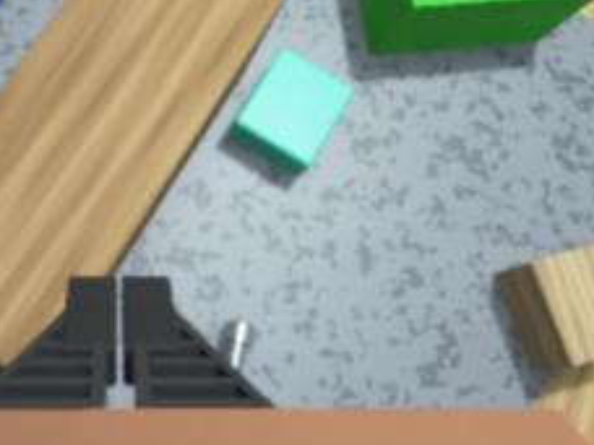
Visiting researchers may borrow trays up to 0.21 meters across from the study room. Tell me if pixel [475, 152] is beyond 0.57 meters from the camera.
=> no
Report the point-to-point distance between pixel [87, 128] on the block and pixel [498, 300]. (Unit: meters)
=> 0.206 meters
